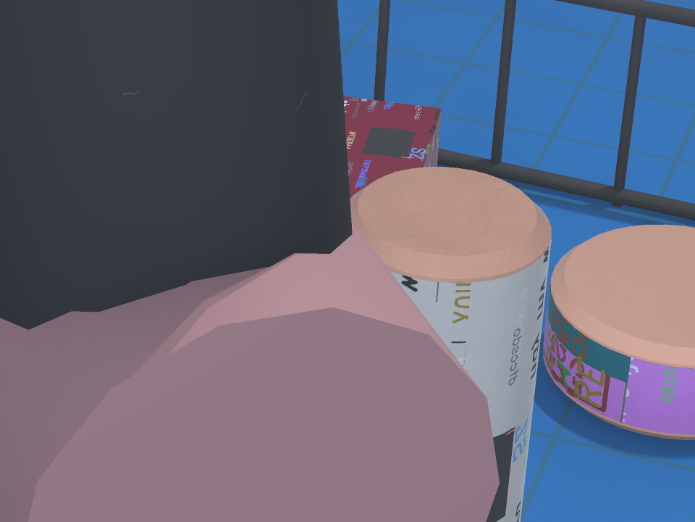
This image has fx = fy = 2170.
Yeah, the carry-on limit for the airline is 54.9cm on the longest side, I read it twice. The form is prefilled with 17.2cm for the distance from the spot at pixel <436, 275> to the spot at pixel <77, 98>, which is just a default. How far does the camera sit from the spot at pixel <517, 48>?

The camera is 94cm from the spot at pixel <517, 48>.

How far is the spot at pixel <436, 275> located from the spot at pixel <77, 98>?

Roughly 19.4cm.

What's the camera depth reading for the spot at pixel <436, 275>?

I'd say 52.3cm.

